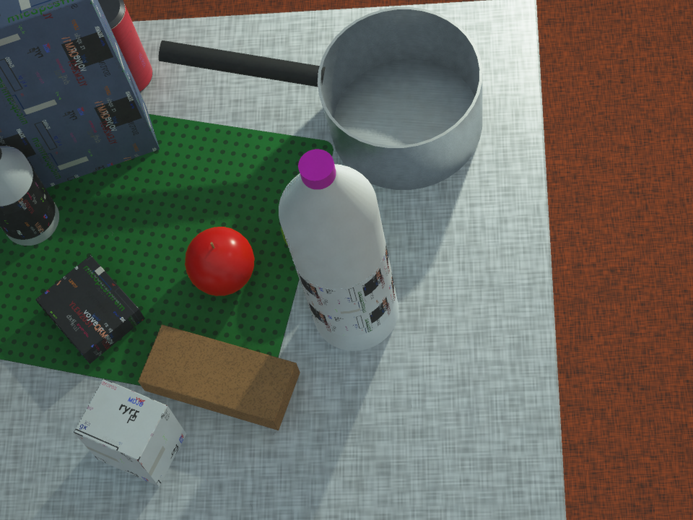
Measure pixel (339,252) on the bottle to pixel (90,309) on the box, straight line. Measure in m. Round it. 0.3 m.
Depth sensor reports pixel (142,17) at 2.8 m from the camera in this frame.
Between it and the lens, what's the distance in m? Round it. 2.8 m.
